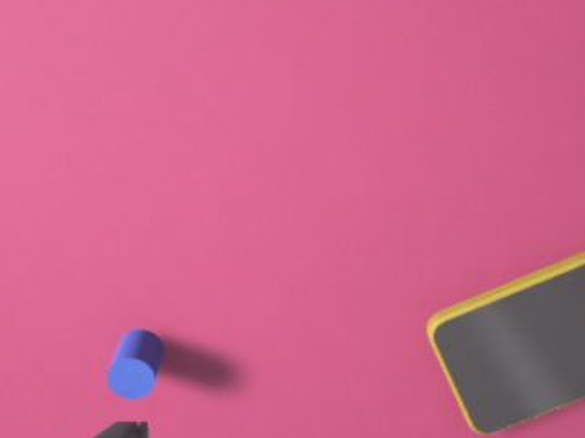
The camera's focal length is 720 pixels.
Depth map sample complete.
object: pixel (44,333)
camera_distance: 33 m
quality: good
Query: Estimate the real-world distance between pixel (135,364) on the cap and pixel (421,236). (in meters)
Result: 0.136 m
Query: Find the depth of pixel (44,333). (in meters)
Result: I think there's been a mix-up: it looks like 0.333 m, not 33 m.
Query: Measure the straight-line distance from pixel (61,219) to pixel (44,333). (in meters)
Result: 0.057 m
